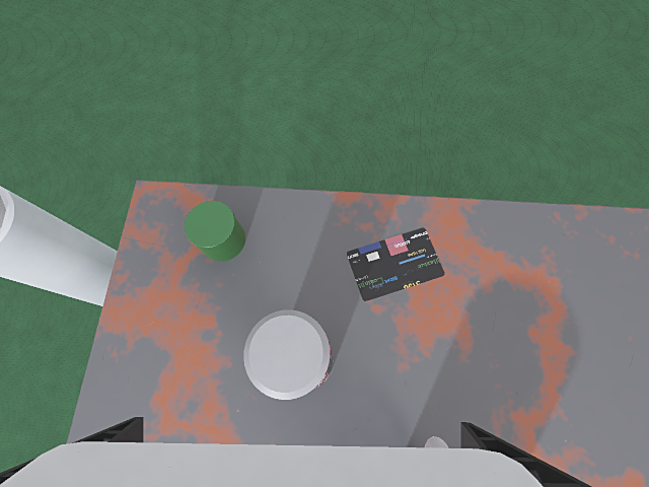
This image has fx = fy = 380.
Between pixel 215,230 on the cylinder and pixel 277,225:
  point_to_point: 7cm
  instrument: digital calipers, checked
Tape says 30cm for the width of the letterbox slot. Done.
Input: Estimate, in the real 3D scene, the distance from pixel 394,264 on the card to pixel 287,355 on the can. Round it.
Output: 18cm
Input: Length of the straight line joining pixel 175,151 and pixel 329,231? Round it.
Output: 117cm
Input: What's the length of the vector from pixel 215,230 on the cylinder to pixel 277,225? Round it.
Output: I get 7cm.
